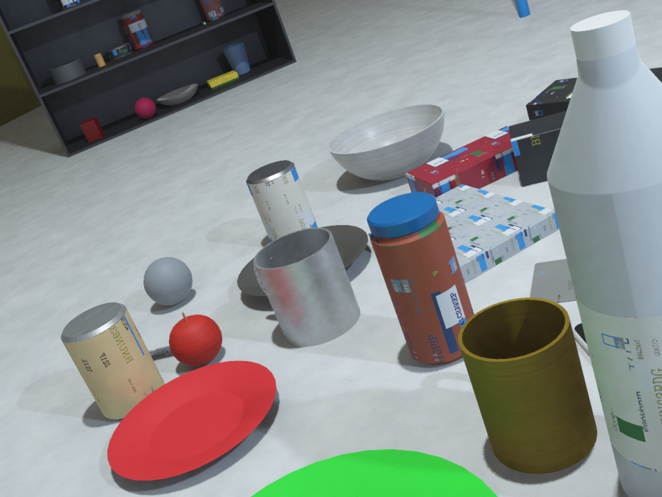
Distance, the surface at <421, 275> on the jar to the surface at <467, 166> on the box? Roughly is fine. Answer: Approximately 42 cm.
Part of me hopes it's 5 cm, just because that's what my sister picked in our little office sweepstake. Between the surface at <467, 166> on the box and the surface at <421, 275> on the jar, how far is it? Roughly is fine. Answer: I get 42 cm.
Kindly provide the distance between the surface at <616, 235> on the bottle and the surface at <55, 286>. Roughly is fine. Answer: That's roughly 110 cm.
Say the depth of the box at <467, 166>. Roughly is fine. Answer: Looks like 106 cm.
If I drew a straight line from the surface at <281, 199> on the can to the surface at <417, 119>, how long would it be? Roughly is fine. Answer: Looks like 34 cm.
